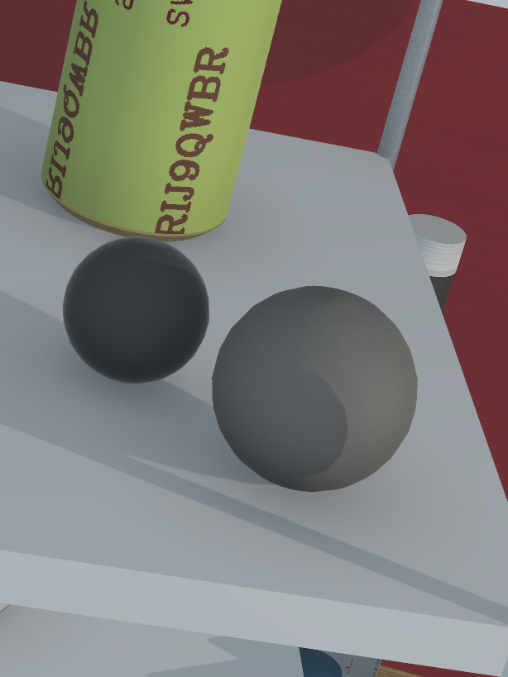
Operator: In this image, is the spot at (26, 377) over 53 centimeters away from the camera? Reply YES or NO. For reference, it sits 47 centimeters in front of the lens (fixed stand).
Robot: NO
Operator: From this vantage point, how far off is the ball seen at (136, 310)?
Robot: about 46 centimeters
